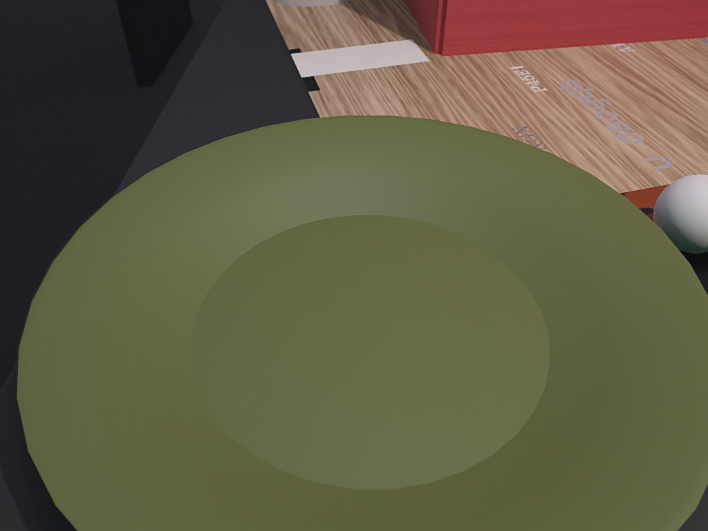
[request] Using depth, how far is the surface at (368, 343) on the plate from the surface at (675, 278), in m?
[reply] 0.091 meters
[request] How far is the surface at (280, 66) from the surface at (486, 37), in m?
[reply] 0.11 meters
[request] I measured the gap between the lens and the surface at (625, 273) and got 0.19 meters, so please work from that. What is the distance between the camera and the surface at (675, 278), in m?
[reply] 0.181 meters
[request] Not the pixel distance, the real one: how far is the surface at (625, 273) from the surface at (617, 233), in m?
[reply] 0.016 meters
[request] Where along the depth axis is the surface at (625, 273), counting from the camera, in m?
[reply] 0.19 meters
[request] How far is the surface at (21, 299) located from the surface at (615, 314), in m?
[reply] 1.475 meters
